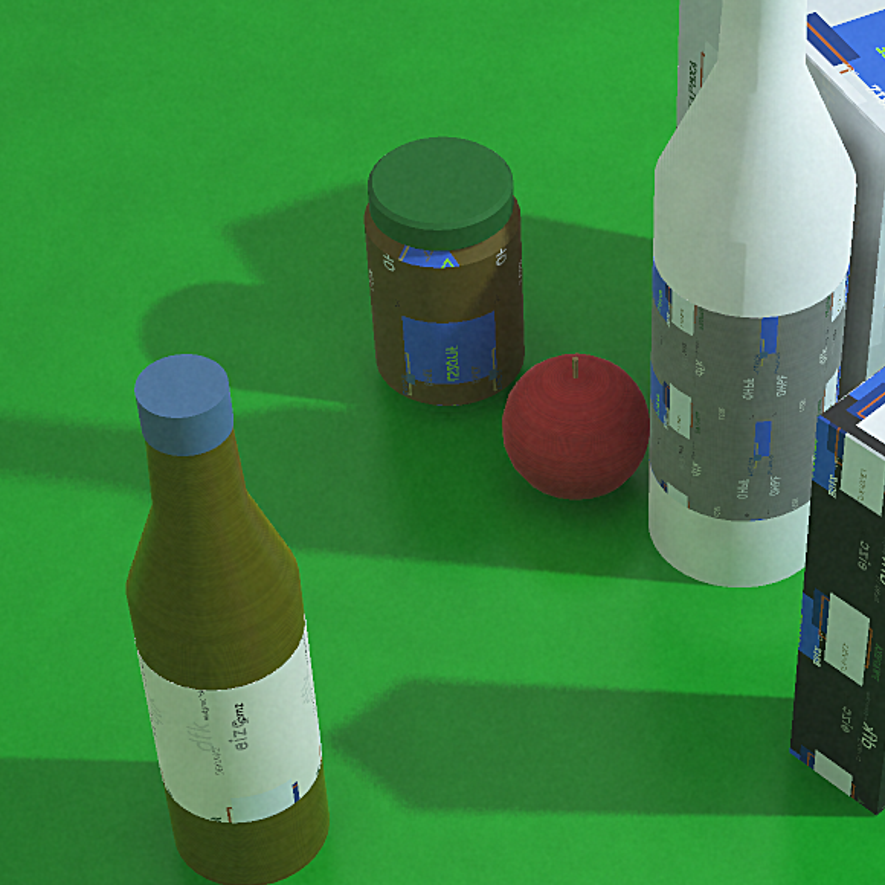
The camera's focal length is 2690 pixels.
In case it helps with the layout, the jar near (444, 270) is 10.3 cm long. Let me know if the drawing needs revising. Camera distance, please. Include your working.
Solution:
Actual span ~ 10.3 cm (your figure)
Edge pixels: (440, 137), (448, 404)
Span in pixels = sqrt((448 - 440)**2 + (404 - 137)**2) = 267 px
Distance = focal length * actual span / span in pixels = 2690 * 10.3 / 267 = 103.8 cm
